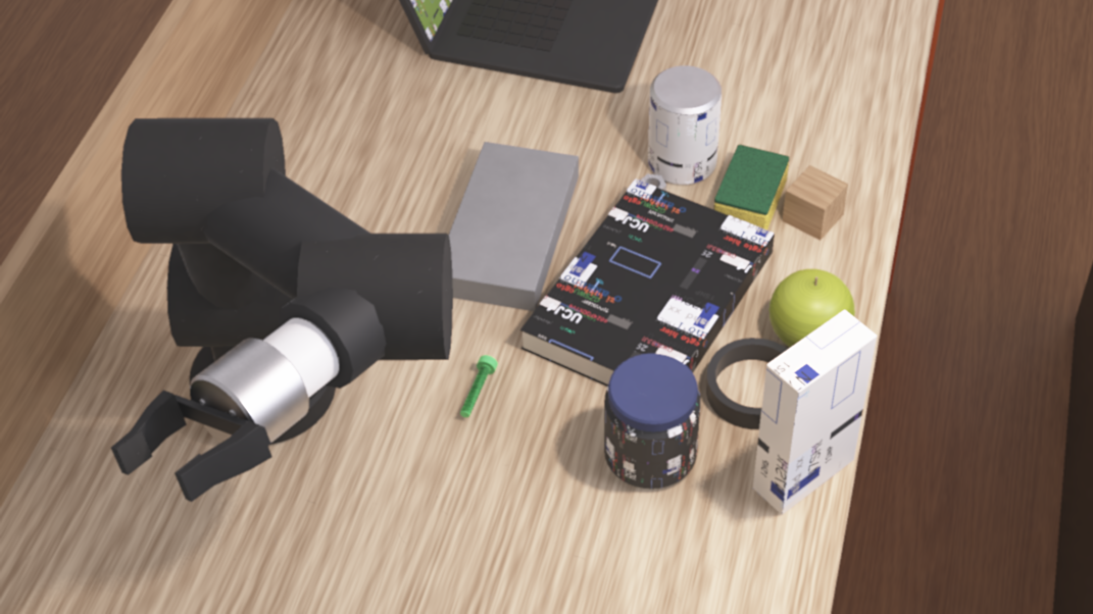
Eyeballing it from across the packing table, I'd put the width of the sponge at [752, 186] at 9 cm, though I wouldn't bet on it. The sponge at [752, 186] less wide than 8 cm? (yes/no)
yes
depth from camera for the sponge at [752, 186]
approx. 180 cm
